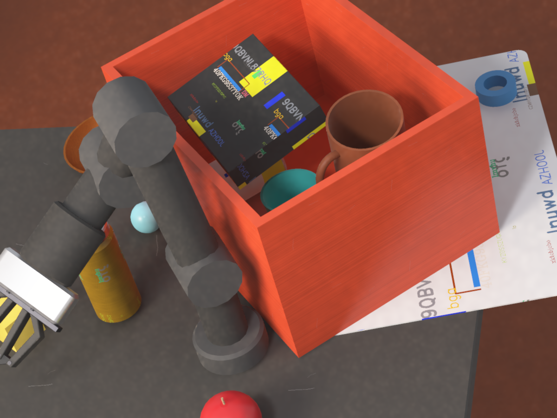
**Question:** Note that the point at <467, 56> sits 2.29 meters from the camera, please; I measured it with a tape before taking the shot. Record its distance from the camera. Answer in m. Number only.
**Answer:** 2.29

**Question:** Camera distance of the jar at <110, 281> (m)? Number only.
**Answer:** 1.26

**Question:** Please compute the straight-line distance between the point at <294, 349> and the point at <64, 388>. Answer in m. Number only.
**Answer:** 0.21

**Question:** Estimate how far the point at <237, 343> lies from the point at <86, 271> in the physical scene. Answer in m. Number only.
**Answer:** 0.15

